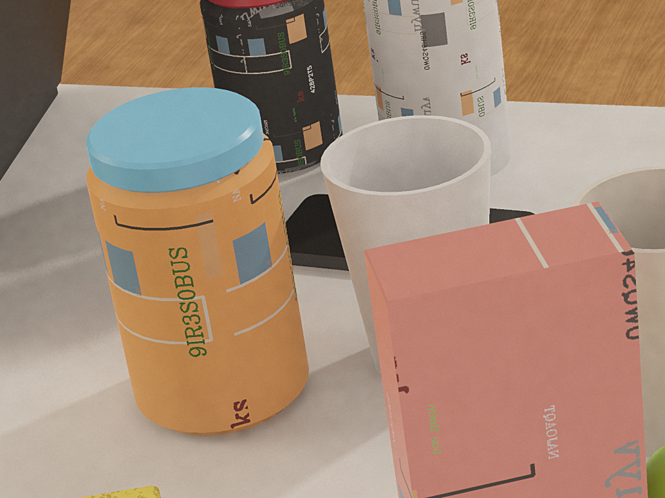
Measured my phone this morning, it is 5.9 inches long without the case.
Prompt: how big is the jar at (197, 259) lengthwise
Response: 6.4 inches

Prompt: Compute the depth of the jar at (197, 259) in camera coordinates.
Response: 32.3 inches

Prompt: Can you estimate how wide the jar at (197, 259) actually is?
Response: 3.3 inches

